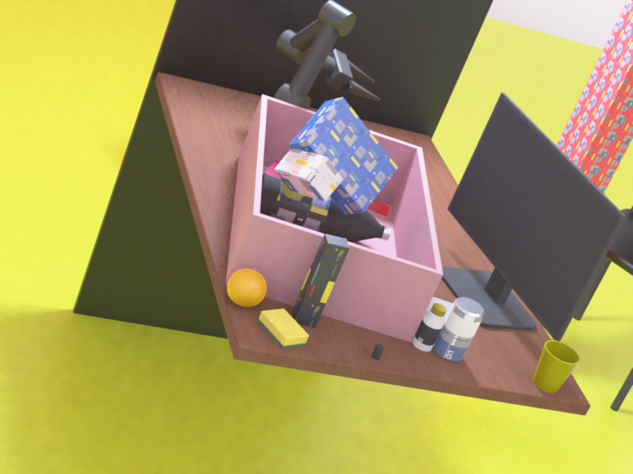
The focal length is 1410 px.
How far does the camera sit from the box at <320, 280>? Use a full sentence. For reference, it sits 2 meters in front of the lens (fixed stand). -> The depth of the box at <320, 280> is 2 meters.
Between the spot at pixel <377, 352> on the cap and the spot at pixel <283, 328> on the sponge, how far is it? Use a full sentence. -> From the spot at pixel <283, 328> on the sponge to the spot at pixel <377, 352> on the cap it is 0.15 meters.
